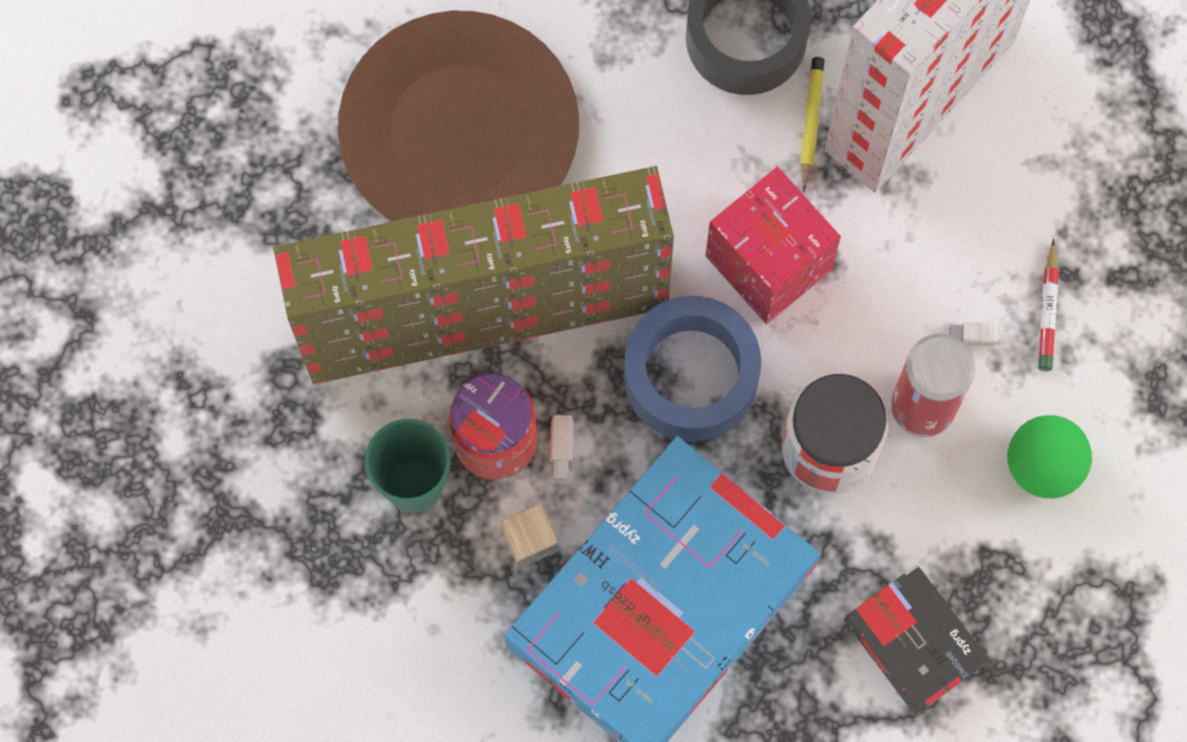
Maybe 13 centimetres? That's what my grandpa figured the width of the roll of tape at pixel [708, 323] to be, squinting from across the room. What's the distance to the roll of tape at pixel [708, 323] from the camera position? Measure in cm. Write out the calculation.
Physical size ≈ 10.8 cm
Opposite edges: (624, 368), (760, 368)
Size in the image = 760 - 624 = 136 px
Focal length ≈ 3020 px
Depth = focal length * physical size / size in the image = 3020 * 10.8 / 136 = 239.8 cm
